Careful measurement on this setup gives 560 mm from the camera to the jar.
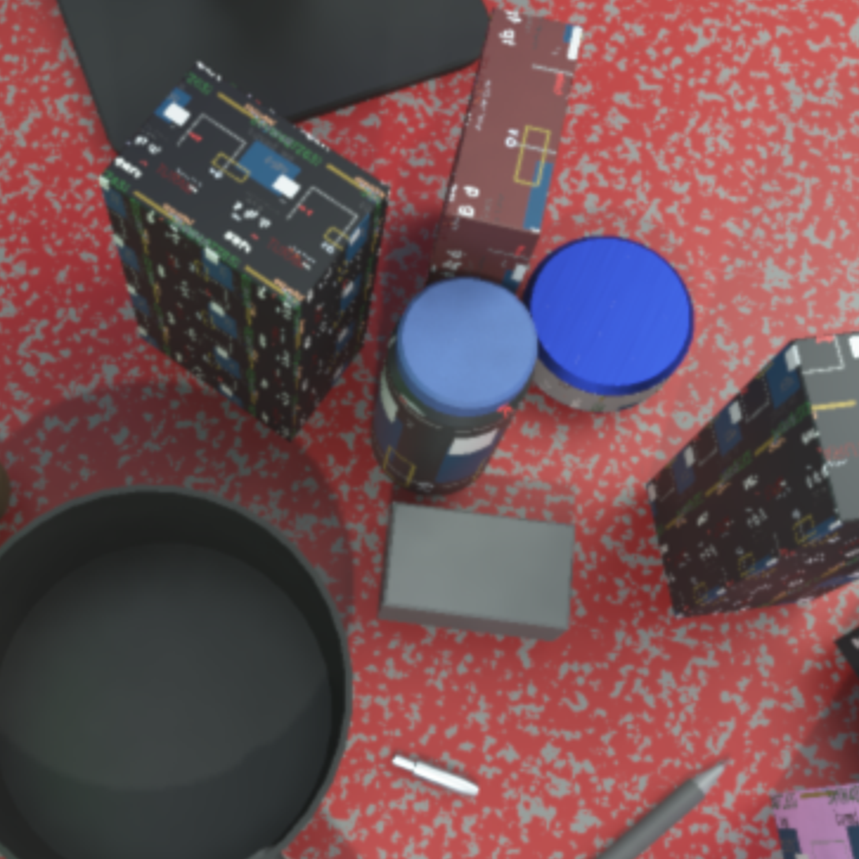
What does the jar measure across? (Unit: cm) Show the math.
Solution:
Distance = 56.0 cm, as given
Opposite edges: (388, 352), (509, 418)
Size in the image = √((509 − 388)² + (418 − 352)²) = 138 px
Focal length ≈ 1380 px
Real size = distance × size in the image ÷ focal length = 56.0 × 138 ÷ 1380 = 5.6 cm
